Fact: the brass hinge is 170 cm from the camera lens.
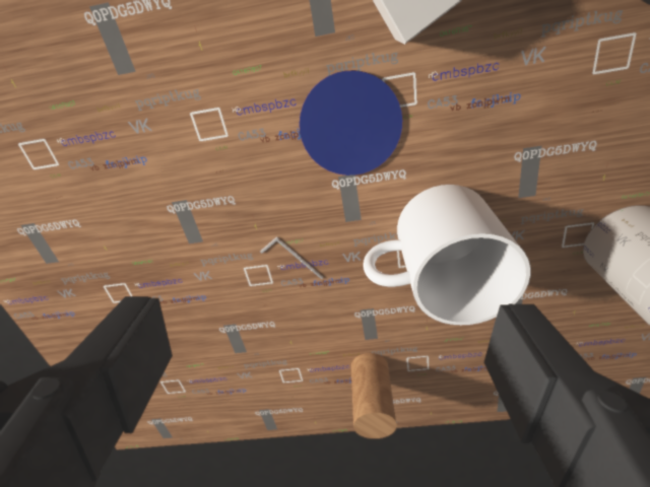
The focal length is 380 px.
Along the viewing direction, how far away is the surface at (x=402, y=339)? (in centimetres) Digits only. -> 45.2
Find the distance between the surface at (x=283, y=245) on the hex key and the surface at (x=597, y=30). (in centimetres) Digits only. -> 30.8
